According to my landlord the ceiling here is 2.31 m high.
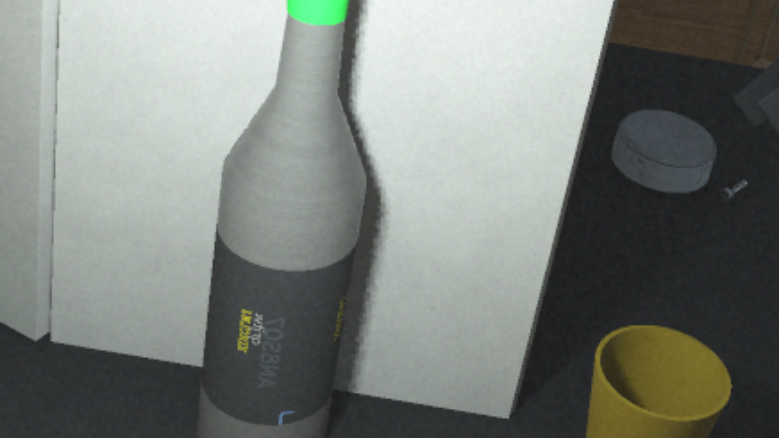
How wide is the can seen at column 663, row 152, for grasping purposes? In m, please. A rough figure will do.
0.08
